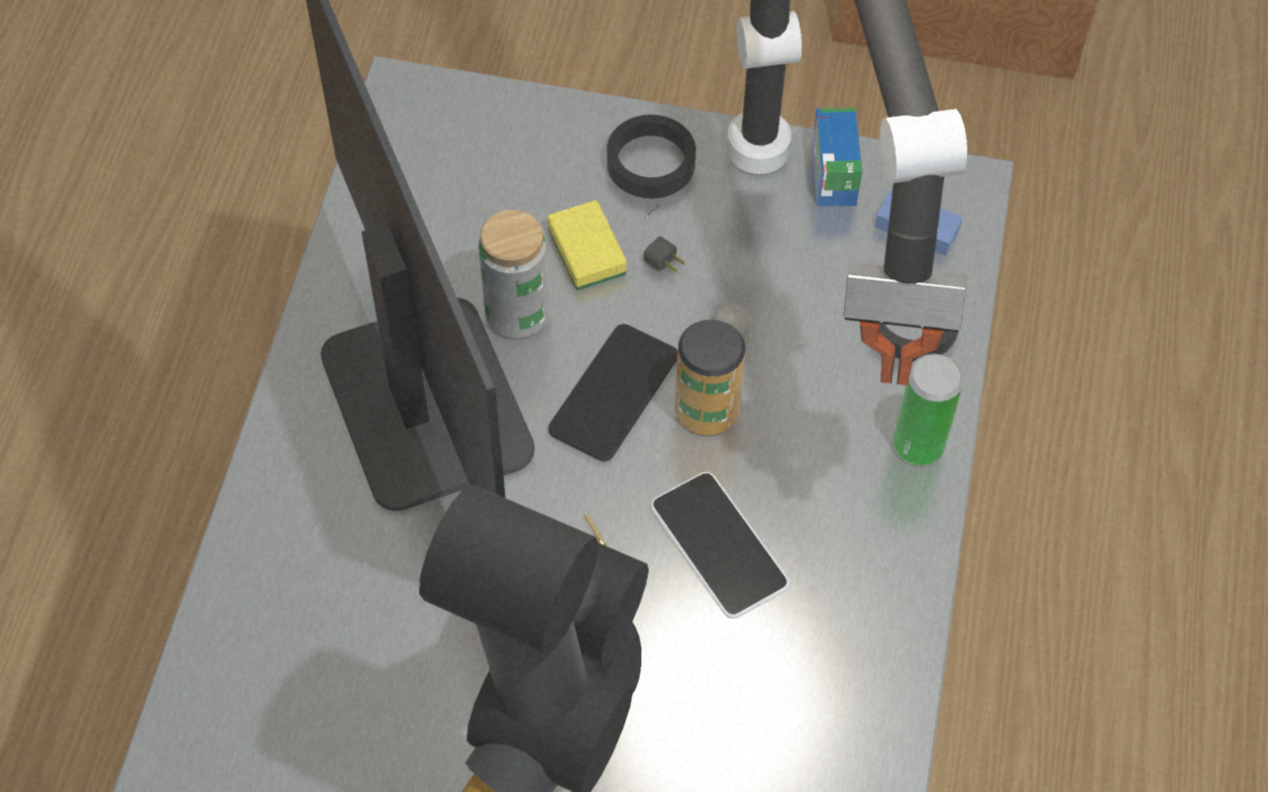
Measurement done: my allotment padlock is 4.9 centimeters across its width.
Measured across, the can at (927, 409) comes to 5 centimeters.
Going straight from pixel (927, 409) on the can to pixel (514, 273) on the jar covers 43 centimeters.
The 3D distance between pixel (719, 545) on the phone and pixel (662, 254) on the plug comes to 34 centimeters.
